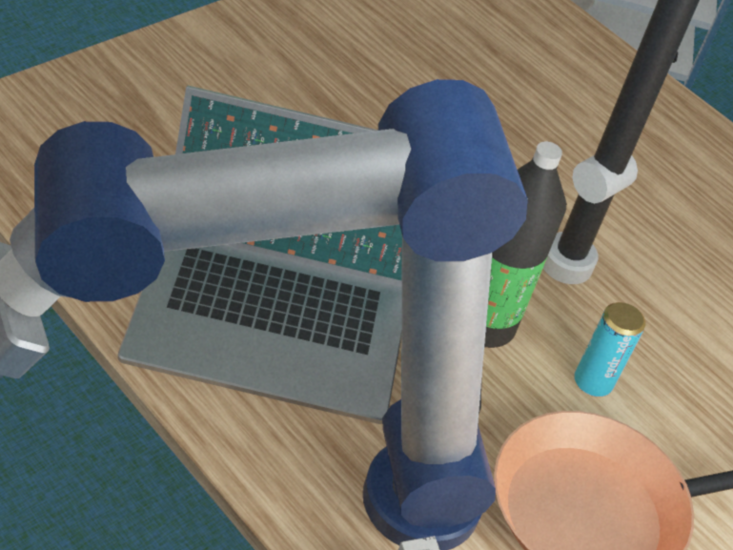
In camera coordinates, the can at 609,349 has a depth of 163 cm.
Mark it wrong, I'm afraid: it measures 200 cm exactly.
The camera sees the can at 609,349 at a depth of 200 cm.
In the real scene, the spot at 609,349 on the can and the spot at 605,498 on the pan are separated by 22 cm, point to point.
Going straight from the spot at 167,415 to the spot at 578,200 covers 76 cm.
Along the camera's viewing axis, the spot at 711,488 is 194 cm out.
